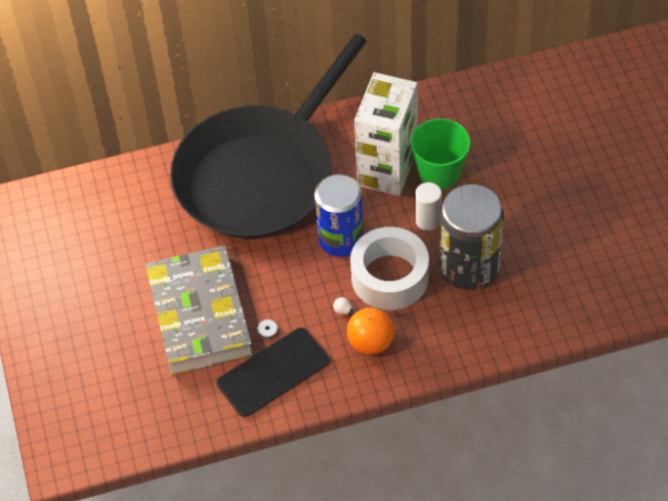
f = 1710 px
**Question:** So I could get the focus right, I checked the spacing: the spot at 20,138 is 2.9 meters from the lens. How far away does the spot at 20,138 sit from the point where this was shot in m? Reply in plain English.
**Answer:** That's 2.9 meters.

